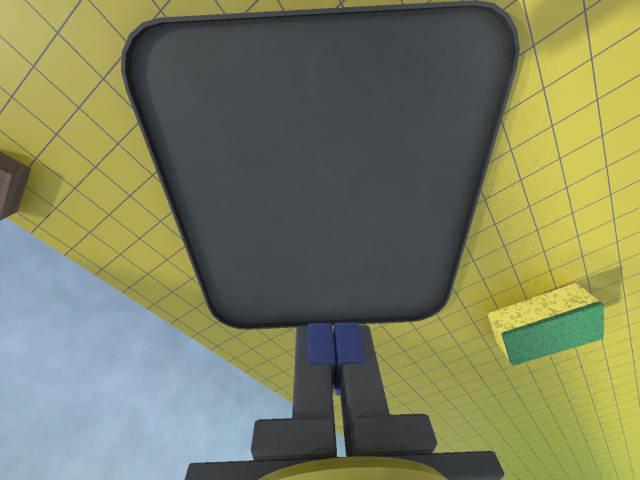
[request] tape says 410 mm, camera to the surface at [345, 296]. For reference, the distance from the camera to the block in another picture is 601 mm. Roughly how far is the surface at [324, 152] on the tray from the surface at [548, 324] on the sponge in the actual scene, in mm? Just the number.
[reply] 397
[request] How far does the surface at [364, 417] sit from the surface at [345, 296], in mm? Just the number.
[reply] 303
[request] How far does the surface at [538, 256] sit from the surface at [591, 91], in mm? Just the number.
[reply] 207
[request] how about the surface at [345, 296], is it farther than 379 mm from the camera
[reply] yes
